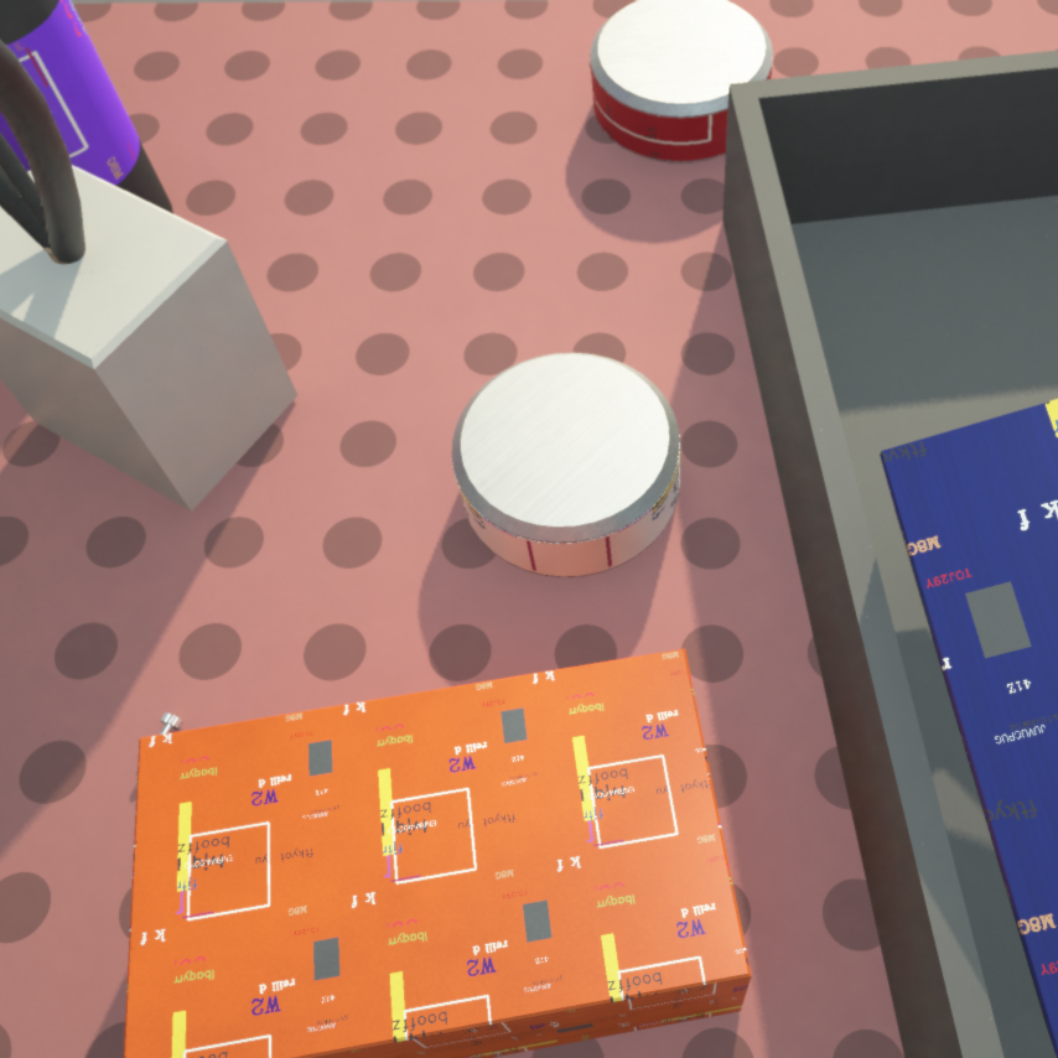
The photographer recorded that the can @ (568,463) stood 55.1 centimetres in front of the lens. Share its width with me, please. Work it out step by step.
Distance ~ 55.1 cm (given)
Edges: (454, 465), (679, 465)
Apparent size = 679 - 454 = 225 px
Focal length ~ 1190 px
True size = distance * apparent size / focal length = 55.1 * 225 / 1190 = 10.4 cm
